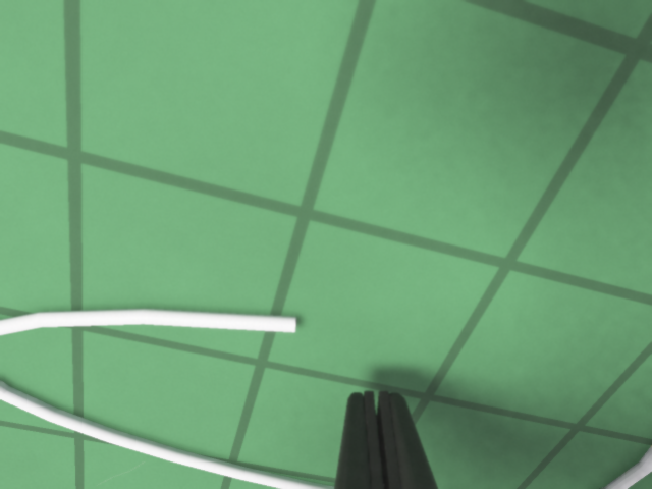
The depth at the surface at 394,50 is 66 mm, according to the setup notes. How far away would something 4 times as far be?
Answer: 264 mm.
